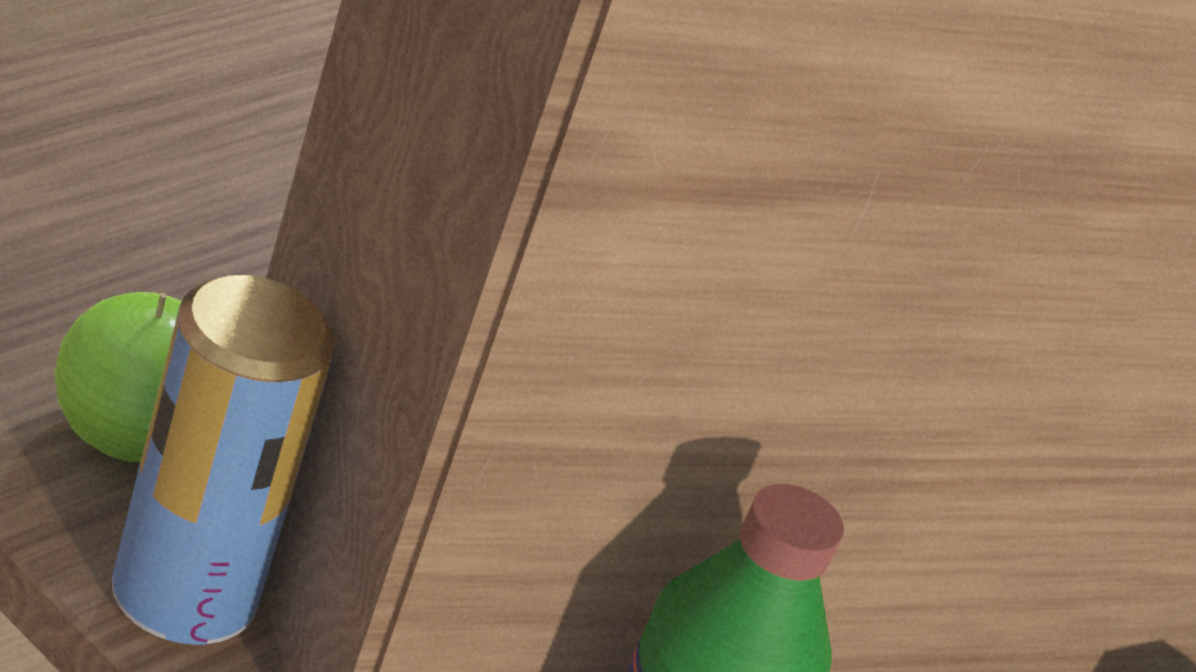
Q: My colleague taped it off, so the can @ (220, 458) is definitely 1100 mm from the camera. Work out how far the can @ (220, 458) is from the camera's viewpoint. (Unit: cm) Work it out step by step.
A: Distance ~ 110.0 cm (from the question)
Answer: 110.0 cm
